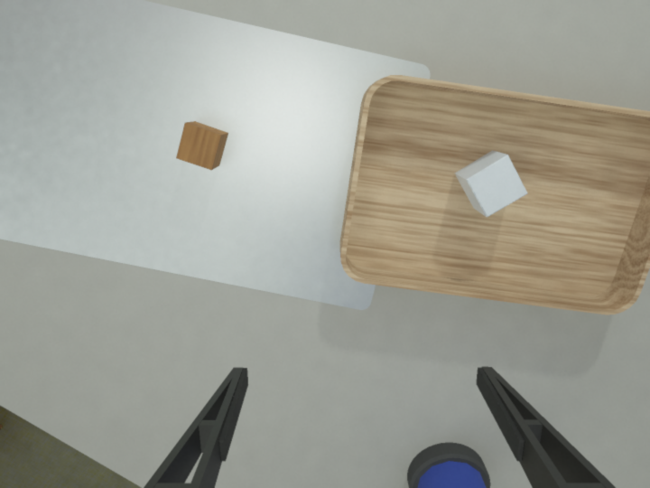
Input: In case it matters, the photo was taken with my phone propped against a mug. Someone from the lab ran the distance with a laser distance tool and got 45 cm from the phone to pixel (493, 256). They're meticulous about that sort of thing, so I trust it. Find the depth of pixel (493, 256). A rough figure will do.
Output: 45 cm.
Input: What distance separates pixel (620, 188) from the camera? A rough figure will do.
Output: 43 cm.
